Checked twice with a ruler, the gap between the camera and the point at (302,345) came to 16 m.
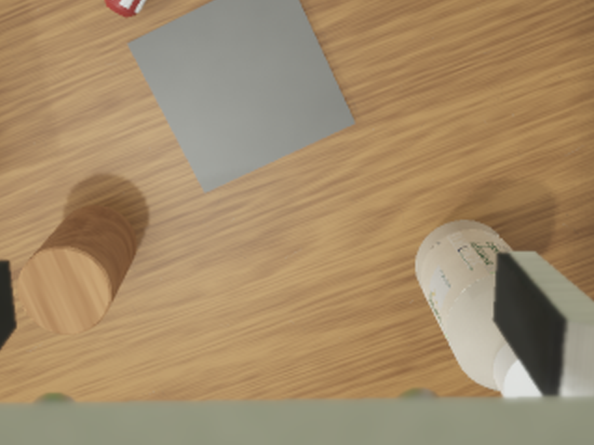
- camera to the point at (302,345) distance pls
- I think there's been a mix-up: it looks like 15.9 in, not 16 m.
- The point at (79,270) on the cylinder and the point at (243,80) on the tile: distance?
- Just about 4.7 in.
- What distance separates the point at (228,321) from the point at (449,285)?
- I get 5 in.
